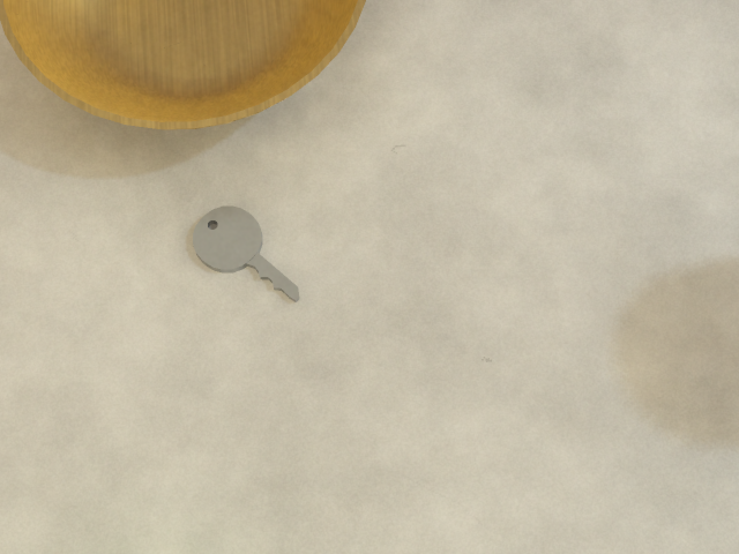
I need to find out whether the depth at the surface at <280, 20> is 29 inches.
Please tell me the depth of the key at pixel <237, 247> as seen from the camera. Its depth is about 18.1 inches.
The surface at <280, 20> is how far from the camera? 19.6 inches from the camera.
